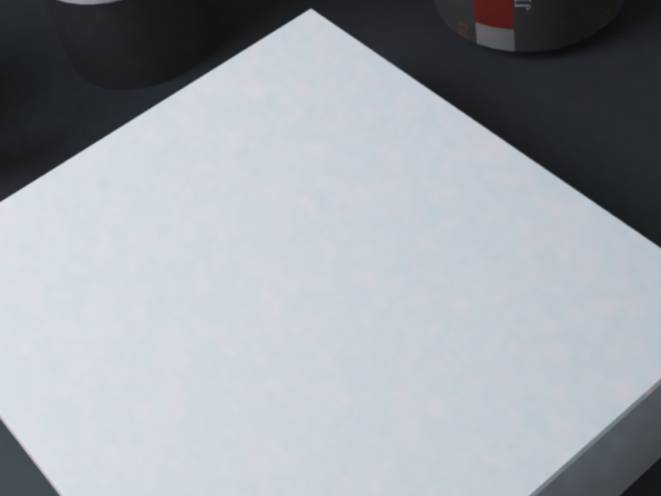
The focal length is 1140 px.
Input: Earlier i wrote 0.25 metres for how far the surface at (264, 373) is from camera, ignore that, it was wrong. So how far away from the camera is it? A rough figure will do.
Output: Maybe 0.29 metres.
